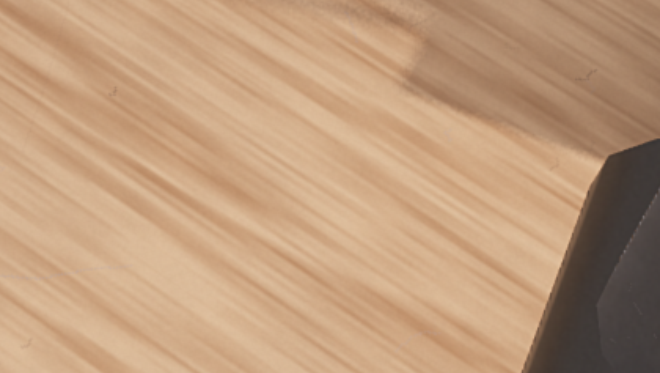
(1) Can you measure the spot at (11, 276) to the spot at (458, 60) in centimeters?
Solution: They're about 15.8 cm apart.
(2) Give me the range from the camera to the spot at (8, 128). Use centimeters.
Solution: Maybe 89.7 cm.
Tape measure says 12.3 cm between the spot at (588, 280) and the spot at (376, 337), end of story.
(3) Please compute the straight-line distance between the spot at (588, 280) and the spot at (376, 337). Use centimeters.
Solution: I'll go with the given 12.3 cm.
